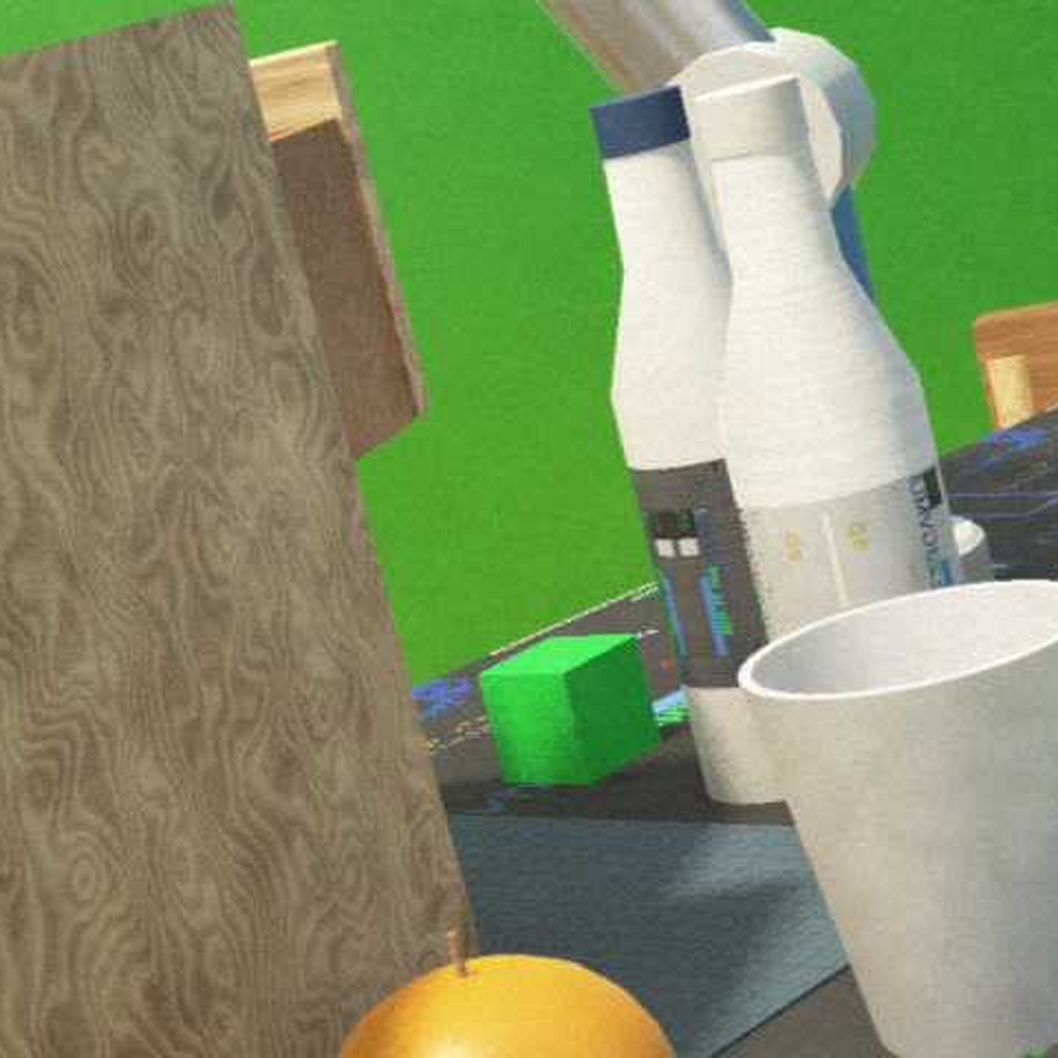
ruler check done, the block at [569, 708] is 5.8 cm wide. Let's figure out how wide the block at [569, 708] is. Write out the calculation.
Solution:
Physical size = 5.8 cm (given)
No estimate is needed, so the answer is 5.8 cm.
